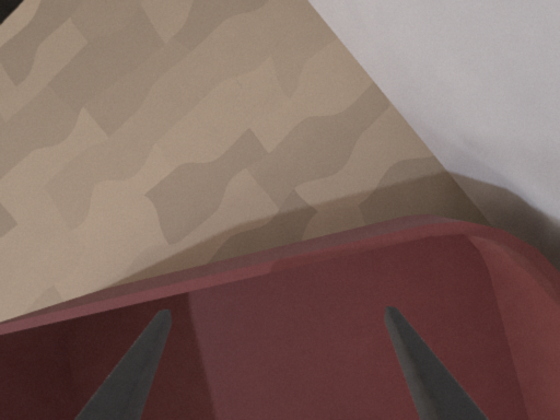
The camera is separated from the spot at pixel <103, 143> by 26.1 cm.
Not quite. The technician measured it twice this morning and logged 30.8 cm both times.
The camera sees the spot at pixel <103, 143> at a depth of 30.8 cm.
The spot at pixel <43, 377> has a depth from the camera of 28.7 cm.
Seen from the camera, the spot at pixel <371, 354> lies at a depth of 26.7 cm.
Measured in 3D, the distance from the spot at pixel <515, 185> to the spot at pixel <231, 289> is 18.4 cm.
